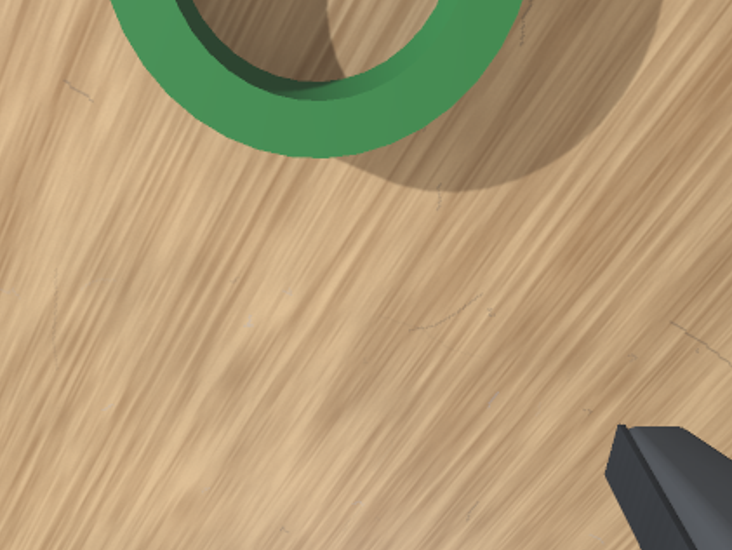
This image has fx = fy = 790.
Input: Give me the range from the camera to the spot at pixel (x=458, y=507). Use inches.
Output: around 12.2 inches
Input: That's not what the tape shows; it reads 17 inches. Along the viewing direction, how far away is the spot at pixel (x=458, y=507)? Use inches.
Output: 17 inches
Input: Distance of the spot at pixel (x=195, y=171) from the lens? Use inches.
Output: around 13.4 inches
